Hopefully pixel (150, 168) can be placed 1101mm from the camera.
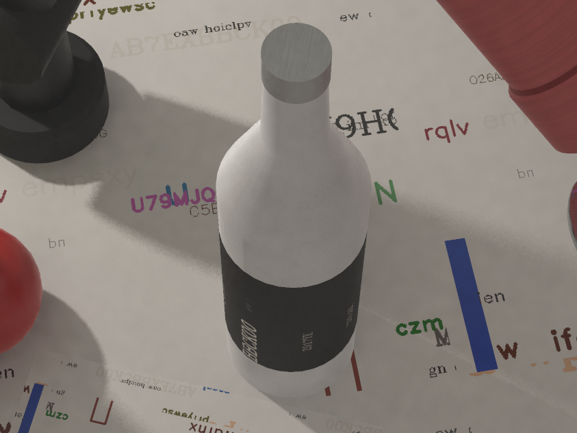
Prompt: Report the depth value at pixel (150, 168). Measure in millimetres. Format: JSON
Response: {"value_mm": 957}

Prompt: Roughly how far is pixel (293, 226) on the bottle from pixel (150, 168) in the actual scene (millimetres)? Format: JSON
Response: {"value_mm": 265}

